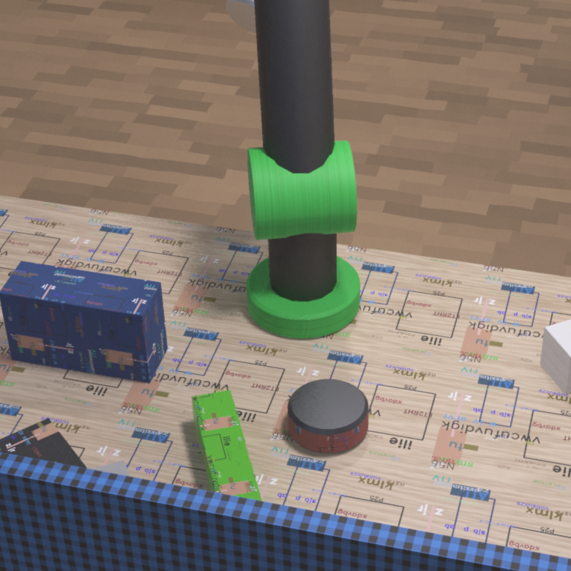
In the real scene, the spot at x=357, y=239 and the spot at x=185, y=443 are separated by 1.5 m, point to point.
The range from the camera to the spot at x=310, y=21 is 1.4 m.
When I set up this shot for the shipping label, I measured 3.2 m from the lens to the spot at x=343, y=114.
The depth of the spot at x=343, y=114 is 3.2 m.
